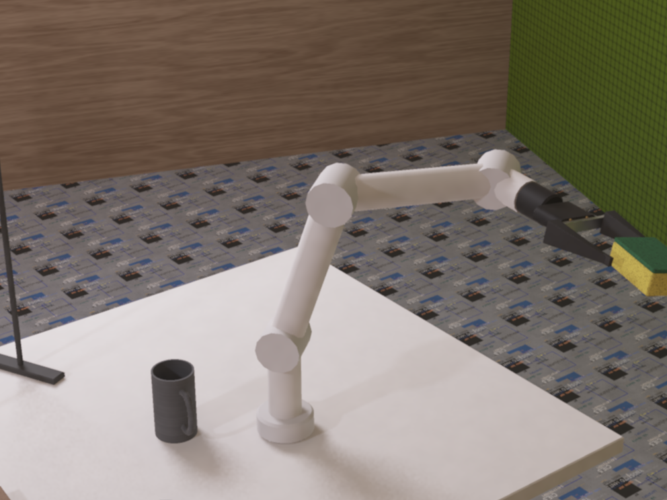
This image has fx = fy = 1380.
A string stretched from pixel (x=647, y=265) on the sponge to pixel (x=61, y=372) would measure 1m.
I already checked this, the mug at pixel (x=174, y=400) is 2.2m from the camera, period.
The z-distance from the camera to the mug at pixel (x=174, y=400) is 2.2m.
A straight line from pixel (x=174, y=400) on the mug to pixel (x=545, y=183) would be 3.6m long.
